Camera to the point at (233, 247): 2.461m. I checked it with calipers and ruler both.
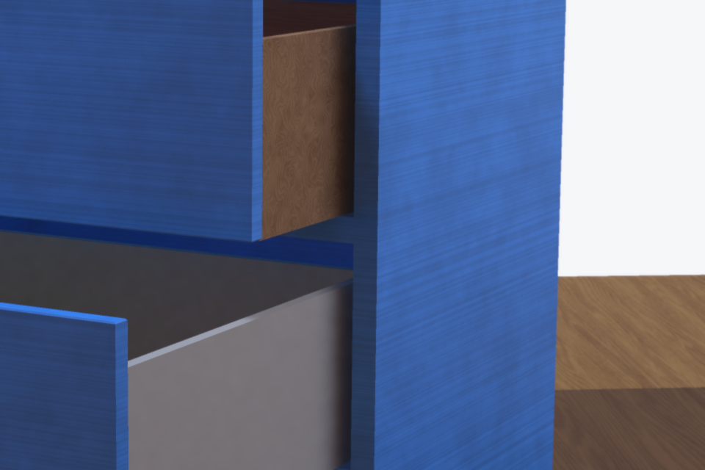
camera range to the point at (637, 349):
7.486m
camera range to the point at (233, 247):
2.461m
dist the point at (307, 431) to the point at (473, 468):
0.3m
